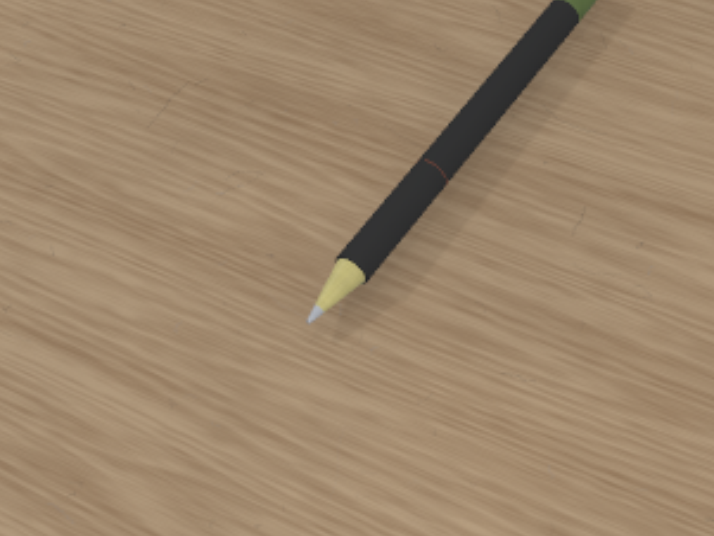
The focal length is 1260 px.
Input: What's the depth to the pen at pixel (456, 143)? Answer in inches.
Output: I'd say 13.7 inches.
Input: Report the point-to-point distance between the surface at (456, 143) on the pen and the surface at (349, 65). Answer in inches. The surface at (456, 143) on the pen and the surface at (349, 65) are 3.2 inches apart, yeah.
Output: It comes to 3.2 inches.
